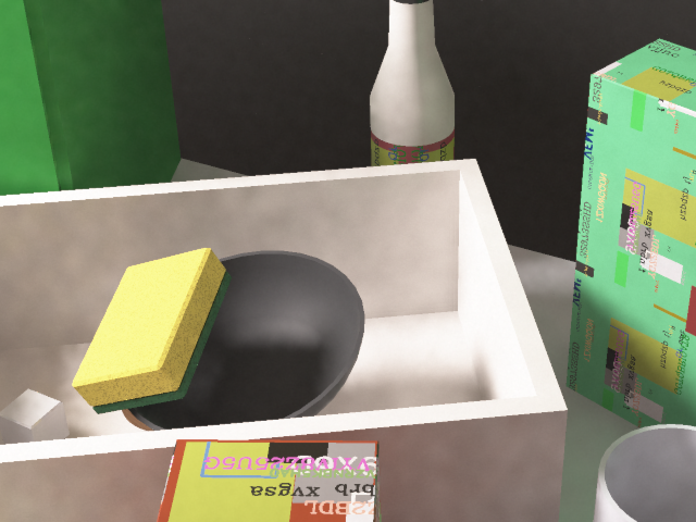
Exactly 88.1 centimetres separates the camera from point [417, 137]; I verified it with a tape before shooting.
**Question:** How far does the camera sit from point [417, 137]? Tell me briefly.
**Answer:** 88.1 centimetres.

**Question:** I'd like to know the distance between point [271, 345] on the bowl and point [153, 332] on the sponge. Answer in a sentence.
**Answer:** It comes to 10.7 centimetres.

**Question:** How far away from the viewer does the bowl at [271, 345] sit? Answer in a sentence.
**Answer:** The depth is 80.5 centimetres.

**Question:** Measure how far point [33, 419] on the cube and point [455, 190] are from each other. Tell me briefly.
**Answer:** 31.1 centimetres

